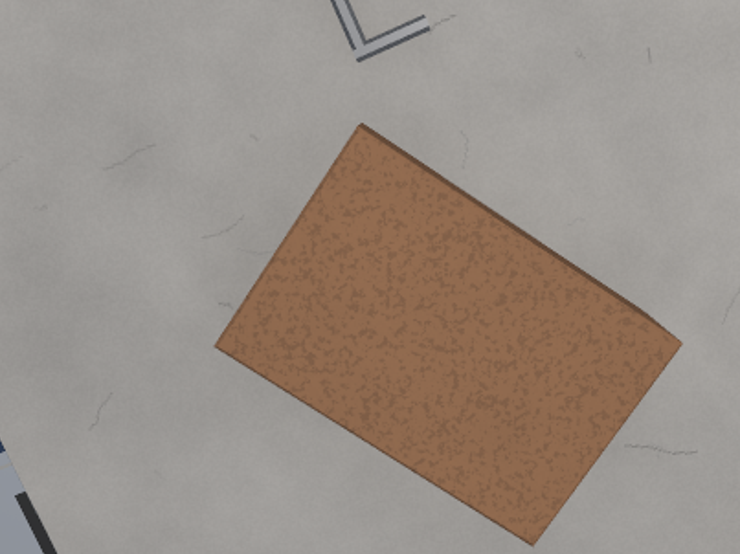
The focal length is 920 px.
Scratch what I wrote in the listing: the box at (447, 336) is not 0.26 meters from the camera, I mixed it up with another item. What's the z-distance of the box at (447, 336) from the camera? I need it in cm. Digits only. 19.5
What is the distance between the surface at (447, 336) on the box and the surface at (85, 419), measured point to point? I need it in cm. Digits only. 9.8
